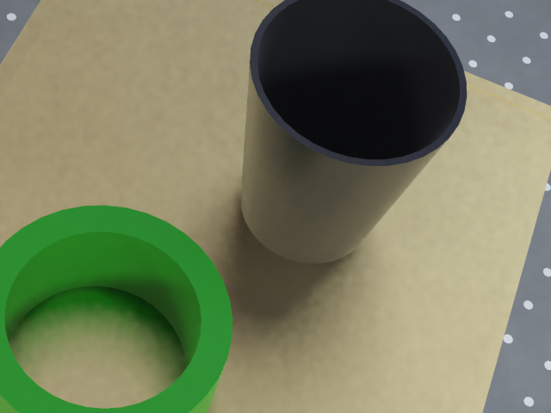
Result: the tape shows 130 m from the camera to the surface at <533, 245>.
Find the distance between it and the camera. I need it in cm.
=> 130 m can't be right. It looks like about 130 centimetres.
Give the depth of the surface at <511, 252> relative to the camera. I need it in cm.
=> Somewhere near 60 centimetres.
